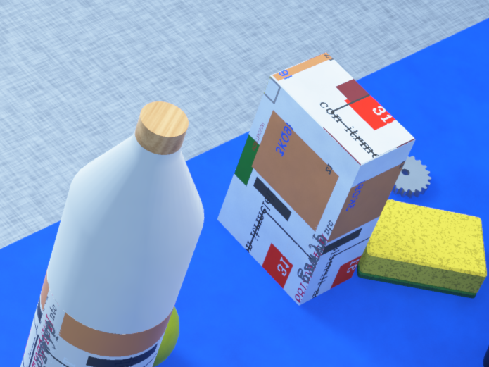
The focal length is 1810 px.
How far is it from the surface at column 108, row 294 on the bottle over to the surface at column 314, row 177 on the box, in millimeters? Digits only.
277
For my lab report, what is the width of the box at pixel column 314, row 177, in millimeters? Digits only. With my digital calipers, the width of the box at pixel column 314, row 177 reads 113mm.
113
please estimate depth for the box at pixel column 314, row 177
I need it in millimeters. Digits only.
1302
